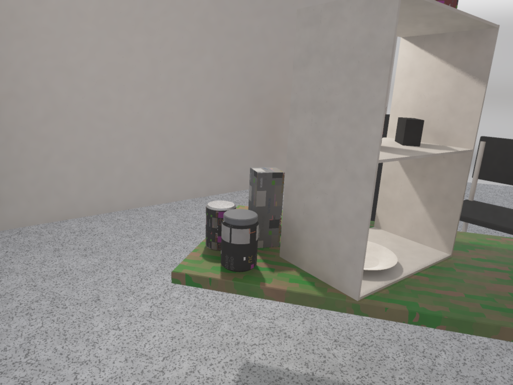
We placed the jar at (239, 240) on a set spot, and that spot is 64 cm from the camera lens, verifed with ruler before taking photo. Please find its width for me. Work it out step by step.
Distance from the camera = 64.0 cm (from the question)
Endpoints: (221, 240), (257, 241)
Size in the image = sqrt((257 - 221)^2 + (241 - 240)^2) = 36 px
Focal length: about 360 px
True size = distance from the camera * size in the image / focal length = 64.0 * 36 / 360 = 6.4 cm
